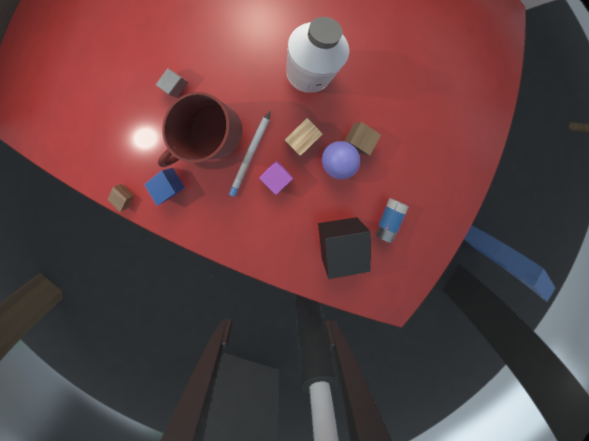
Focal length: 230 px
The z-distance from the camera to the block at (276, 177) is 0.298 metres.
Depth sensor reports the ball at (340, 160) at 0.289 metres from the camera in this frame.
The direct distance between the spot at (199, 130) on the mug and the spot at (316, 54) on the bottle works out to 0.205 metres.
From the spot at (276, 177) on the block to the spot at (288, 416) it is 2.784 metres.
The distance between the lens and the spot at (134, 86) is 0.277 metres.
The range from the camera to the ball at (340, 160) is 0.289 metres.
